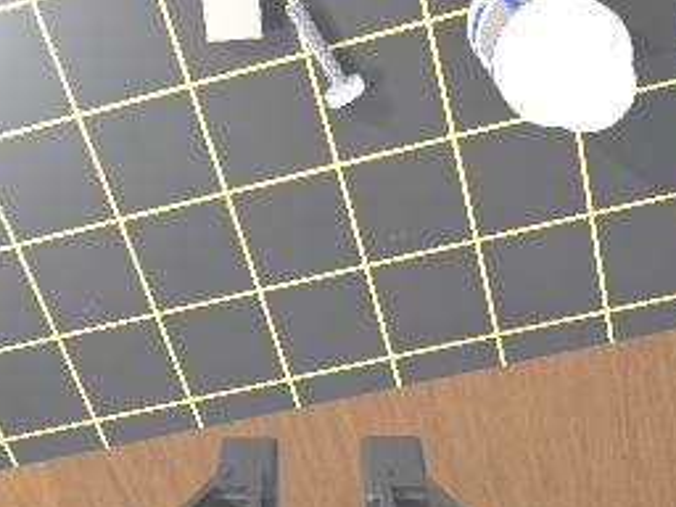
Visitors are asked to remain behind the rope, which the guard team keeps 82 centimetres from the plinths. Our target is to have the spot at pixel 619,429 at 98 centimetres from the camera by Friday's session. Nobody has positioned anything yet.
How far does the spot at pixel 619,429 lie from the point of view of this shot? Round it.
Around 153 centimetres.

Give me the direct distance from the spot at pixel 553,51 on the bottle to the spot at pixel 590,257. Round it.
Around 18 centimetres.

